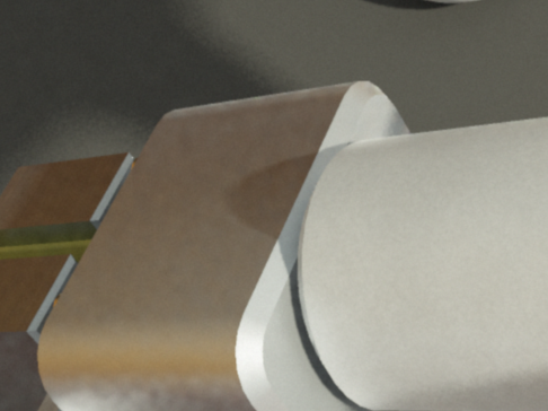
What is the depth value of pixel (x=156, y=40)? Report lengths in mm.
630
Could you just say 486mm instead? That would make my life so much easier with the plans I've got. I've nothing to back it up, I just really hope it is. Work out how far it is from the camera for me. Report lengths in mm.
630
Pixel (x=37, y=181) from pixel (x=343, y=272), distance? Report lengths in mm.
94
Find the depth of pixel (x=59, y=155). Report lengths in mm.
595
